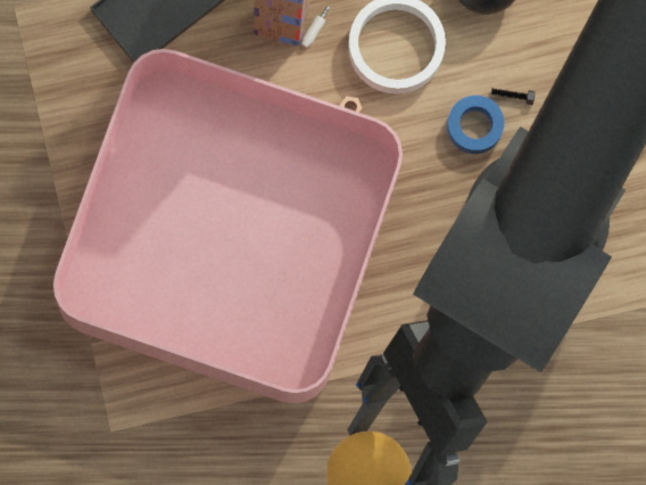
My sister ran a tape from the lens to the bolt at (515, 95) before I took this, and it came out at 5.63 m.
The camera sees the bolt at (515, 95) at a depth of 5.63 m.
